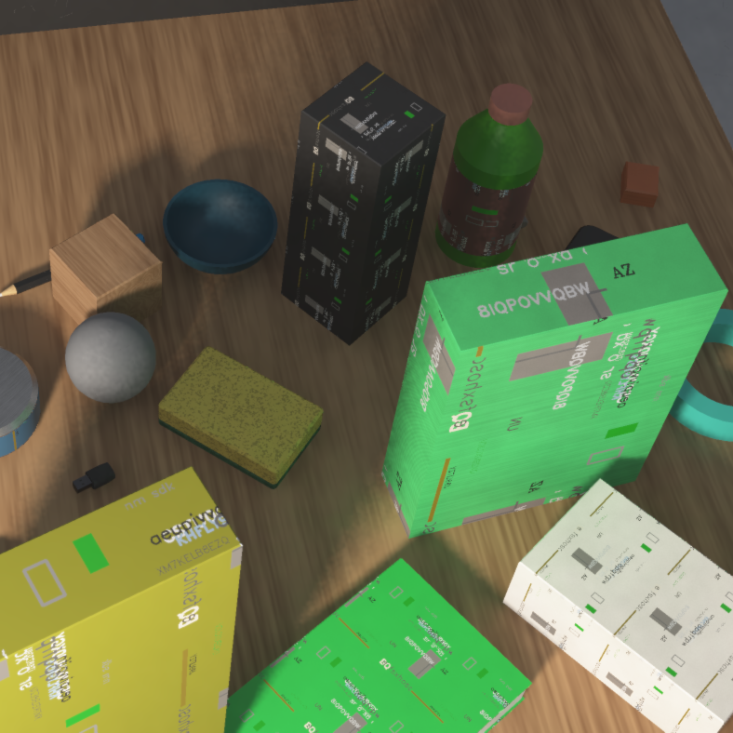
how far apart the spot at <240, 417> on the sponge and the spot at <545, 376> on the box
24.6 cm

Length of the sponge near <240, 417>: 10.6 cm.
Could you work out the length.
The answer is 10.6 cm.

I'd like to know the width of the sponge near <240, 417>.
7 cm

